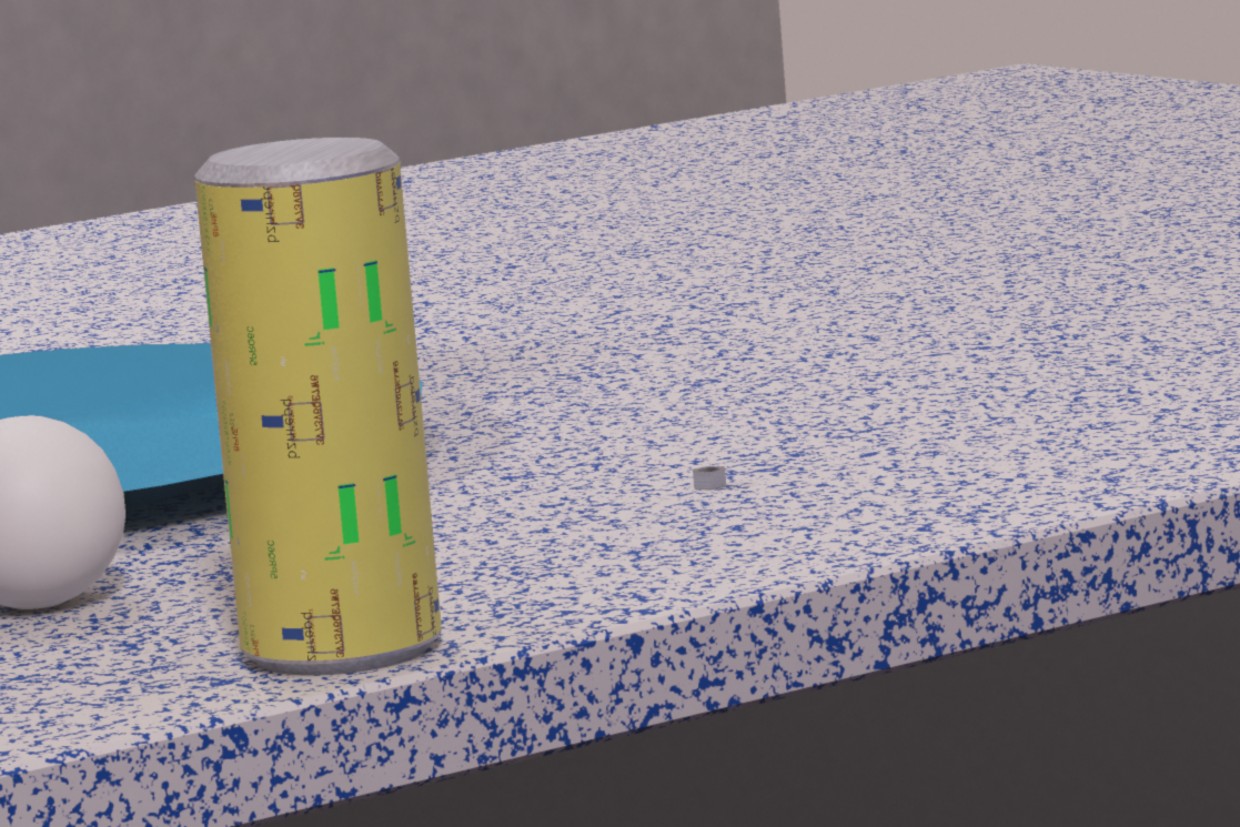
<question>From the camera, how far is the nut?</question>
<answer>1.5 m.</answer>
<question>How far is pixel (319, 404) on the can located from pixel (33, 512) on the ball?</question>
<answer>0.13 m.</answer>
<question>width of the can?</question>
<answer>0.05 m.</answer>
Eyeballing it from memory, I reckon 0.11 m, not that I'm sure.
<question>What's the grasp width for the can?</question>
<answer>0.05 m.</answer>
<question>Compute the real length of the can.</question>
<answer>0.14 m.</answer>
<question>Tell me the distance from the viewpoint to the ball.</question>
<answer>1.39 m.</answer>
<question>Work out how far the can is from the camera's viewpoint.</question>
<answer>1.3 m.</answer>
